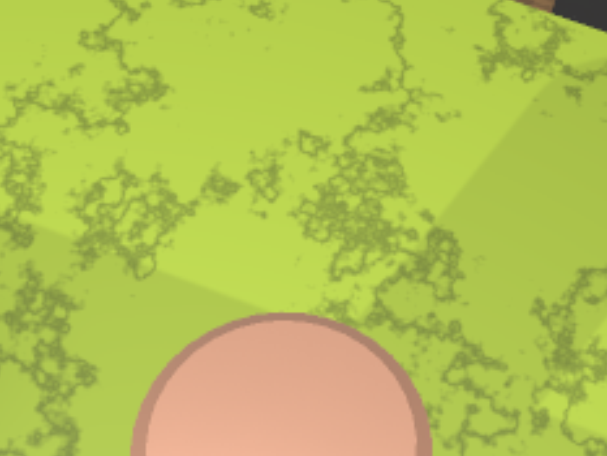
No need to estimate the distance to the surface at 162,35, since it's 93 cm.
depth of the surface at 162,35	93 cm
